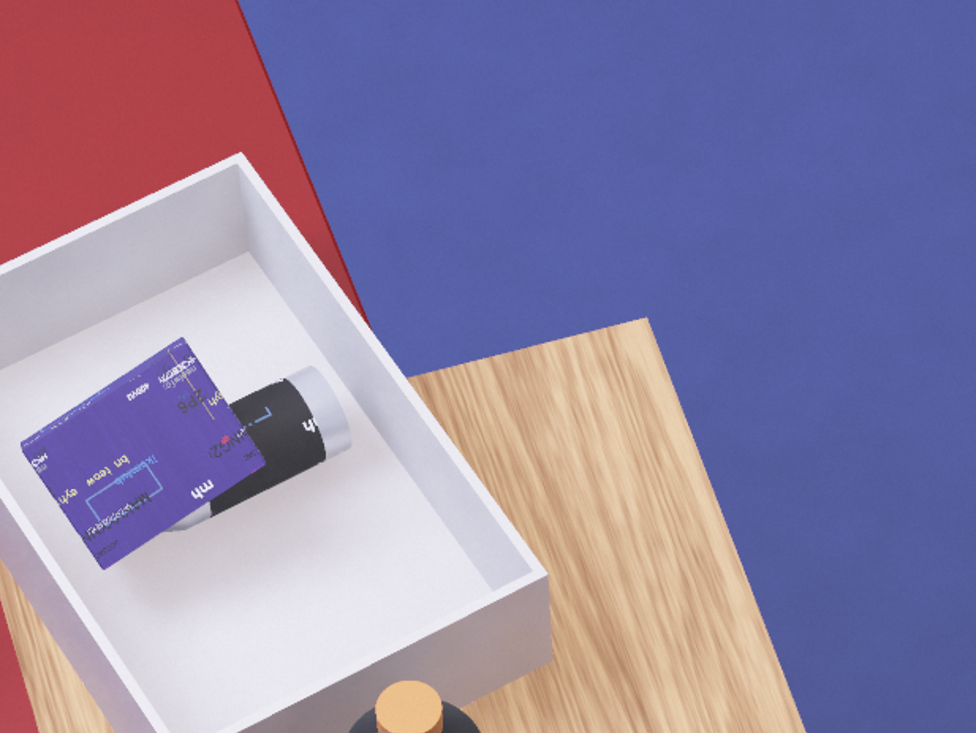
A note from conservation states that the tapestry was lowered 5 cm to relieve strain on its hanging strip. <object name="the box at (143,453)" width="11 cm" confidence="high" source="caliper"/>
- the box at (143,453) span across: 11 cm
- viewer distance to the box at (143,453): 301 cm
